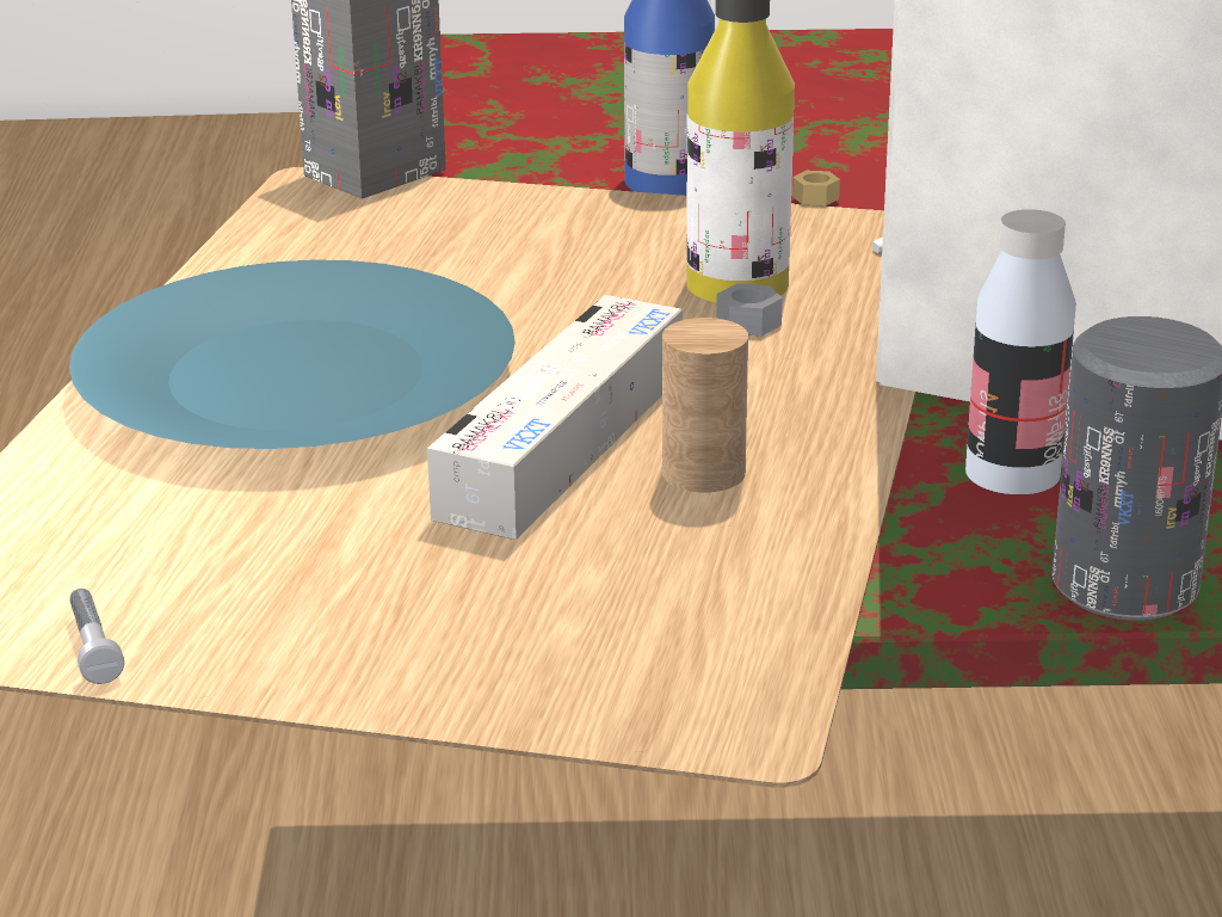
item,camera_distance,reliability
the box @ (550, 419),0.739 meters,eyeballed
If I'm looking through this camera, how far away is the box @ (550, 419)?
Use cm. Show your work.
Actual size ≈ 5.9 cm
Edge pixels: (515, 372), (598, 458)
Size in pixels = √((598 − 515)² + (458 − 372)²) = 120 px
Focal length ≈ 2350 px
Depth = focal length × actual size ÷ size in pixels = 2350 × 5.9 ÷ 120 = 115.5 cm
